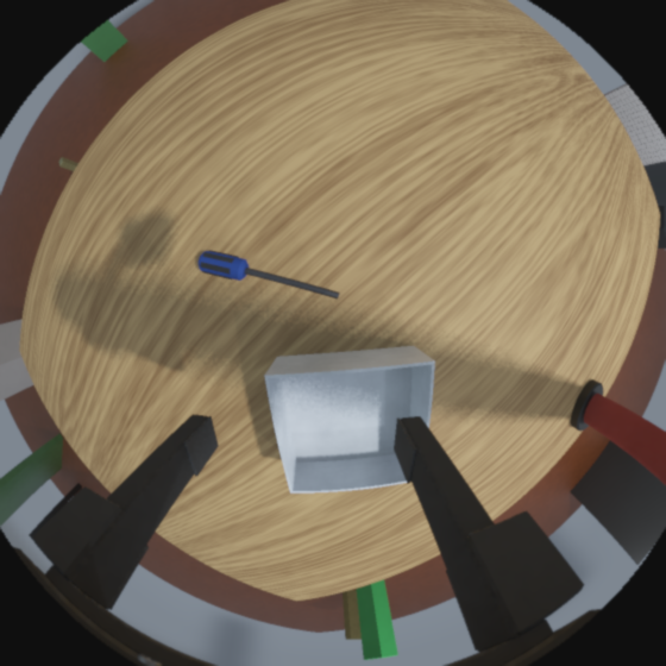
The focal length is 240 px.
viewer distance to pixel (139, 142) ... 15 centimeters.
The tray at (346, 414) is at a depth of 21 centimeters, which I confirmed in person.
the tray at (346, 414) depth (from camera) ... 21 centimeters.
